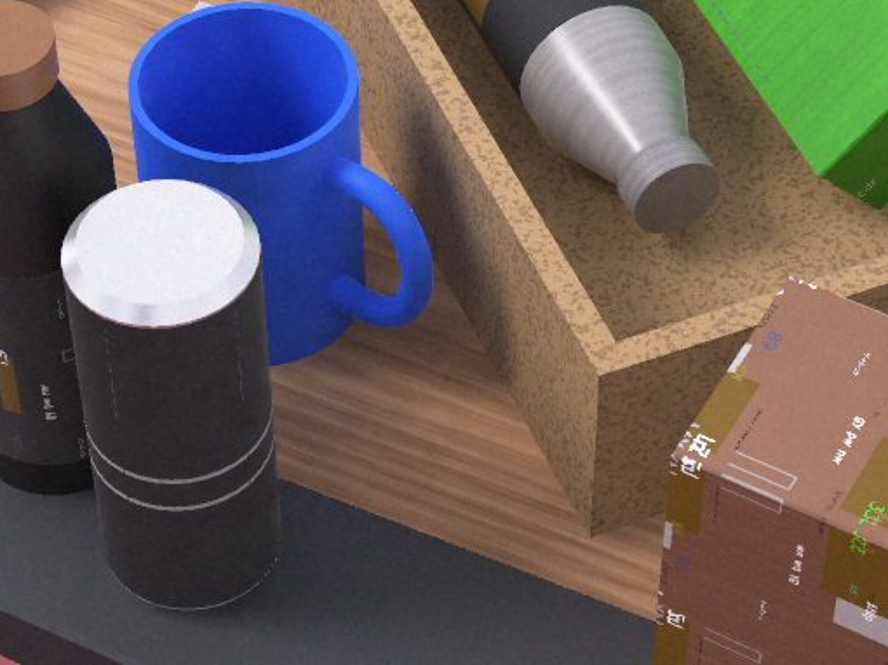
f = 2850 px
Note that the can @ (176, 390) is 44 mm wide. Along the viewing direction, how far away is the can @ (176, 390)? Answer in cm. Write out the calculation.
True size ≈ 4.4 cm (as stated)
Endpoints: (82, 401), (271, 387)
Apparent size = √((271 − 82)² + (401 − 387)²) = 190 px
Distance from the camera = focal length × true size ÷ apparent size = 2850 × 4.4 ÷ 190 = 66.0 cm
